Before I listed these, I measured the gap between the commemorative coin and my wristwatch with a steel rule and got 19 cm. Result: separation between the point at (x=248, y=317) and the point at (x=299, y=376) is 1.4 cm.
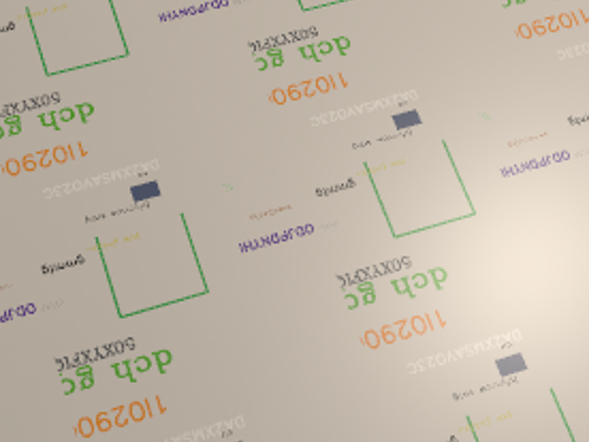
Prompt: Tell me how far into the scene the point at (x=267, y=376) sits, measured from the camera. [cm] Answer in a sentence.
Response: It's 19.1 cm away.

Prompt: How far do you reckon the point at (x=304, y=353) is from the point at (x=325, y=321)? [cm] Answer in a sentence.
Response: It comes to 0.7 cm.

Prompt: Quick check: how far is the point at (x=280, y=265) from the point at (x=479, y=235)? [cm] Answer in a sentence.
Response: I get 3.7 cm.

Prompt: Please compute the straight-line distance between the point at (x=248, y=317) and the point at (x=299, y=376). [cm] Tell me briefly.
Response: Based on your figure, 1.4 cm.

